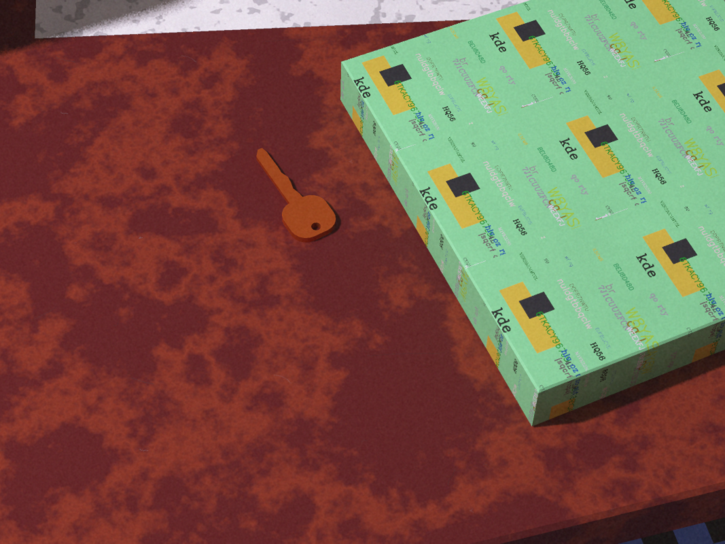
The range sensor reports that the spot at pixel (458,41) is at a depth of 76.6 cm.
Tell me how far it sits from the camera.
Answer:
76.6 cm
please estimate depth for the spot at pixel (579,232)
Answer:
Approx. 70.9 cm
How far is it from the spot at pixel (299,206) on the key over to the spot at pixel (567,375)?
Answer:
Approx. 14.1 cm
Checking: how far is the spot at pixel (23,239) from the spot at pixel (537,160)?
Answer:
Approx. 21.1 cm
